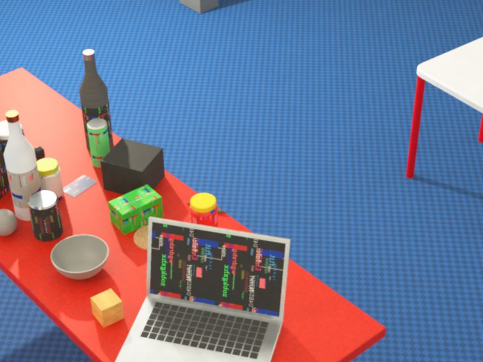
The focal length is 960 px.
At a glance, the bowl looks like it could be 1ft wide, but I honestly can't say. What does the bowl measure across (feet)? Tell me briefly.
0.4ft wide.
